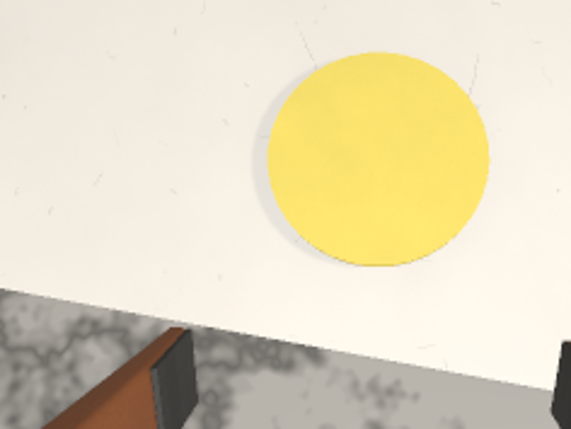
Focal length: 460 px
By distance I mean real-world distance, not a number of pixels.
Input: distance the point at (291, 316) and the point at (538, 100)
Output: Approximately 136 mm.
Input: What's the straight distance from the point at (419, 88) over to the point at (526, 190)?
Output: Approximately 61 mm.
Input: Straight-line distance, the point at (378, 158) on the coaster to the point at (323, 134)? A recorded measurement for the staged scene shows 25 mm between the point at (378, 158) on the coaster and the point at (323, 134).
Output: 25 mm.
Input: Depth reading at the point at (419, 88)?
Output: Approximately 190 mm.
